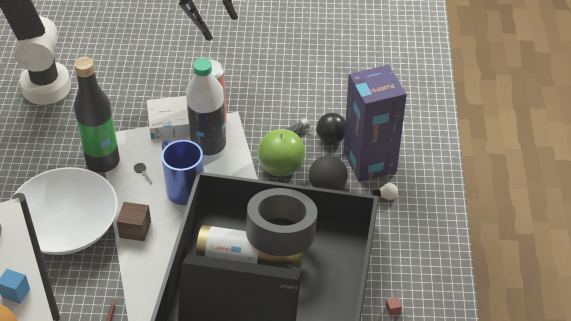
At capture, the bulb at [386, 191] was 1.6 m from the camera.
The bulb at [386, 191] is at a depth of 1.6 m.
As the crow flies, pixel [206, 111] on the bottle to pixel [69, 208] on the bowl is 0.3 m.
